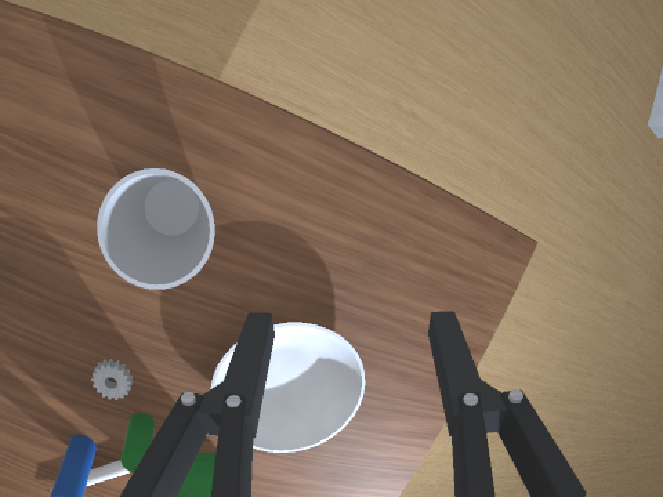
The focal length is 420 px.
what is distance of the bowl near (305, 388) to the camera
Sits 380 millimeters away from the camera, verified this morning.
380 millimeters
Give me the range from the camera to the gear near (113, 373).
320 millimeters
